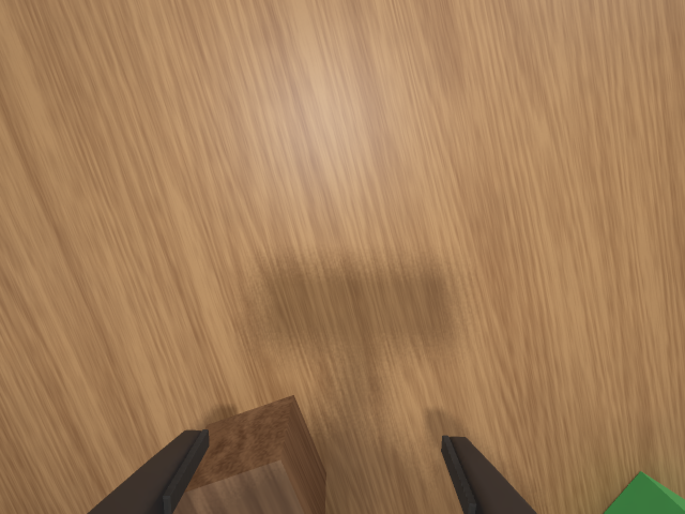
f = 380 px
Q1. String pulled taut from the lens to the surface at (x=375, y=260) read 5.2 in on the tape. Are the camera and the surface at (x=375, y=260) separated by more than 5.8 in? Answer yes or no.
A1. No.

